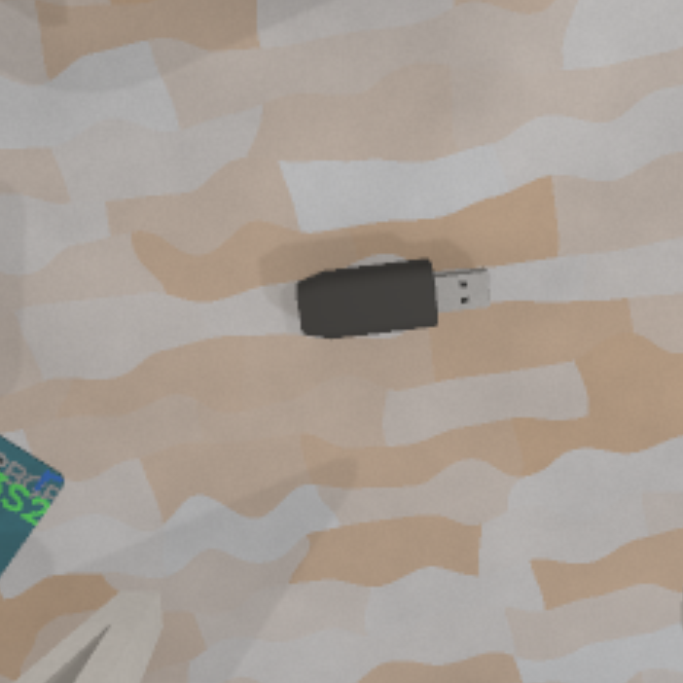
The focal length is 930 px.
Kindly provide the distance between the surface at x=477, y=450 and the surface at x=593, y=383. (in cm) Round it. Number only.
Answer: 3
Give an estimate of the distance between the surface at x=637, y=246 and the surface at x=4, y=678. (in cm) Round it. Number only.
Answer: 19
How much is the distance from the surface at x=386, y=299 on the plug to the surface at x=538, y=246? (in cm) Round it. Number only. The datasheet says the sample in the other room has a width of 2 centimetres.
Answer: 4
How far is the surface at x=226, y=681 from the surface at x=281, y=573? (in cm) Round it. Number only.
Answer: 4
